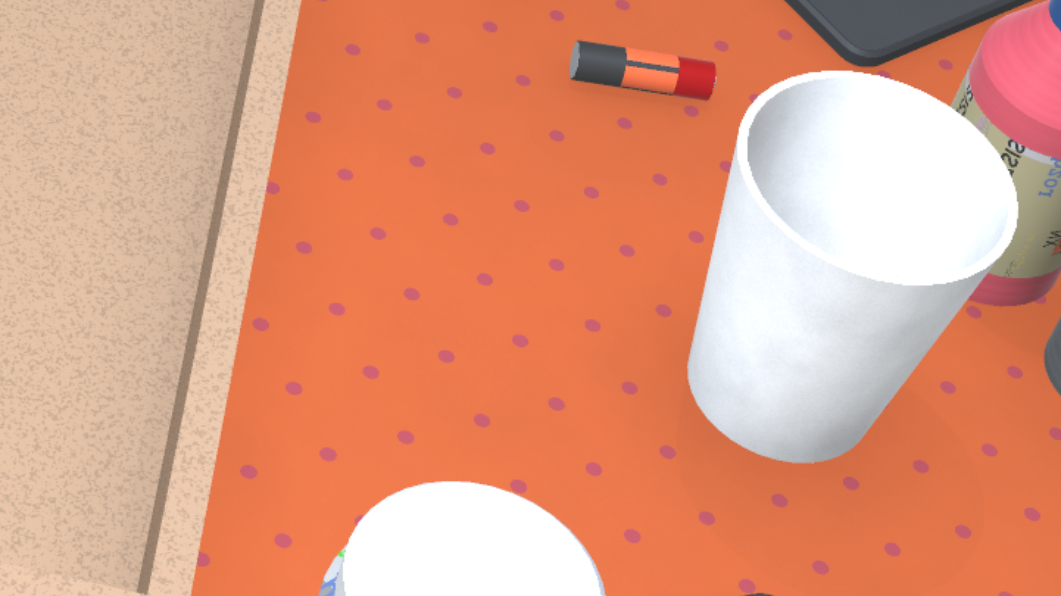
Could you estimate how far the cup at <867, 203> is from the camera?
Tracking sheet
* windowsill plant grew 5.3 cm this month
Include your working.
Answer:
Physical span ≈ 12.5 cm
Edges: (701, 409), (936, 100)
Apparent span = sqrt((936 - 701)^2 + (409 - 100)^2) = 388 px
Focal length ≈ 3450 px
Distance = focal length * physical span / apparent span = 3450 * 12.5 / 388 = 111.1 cm
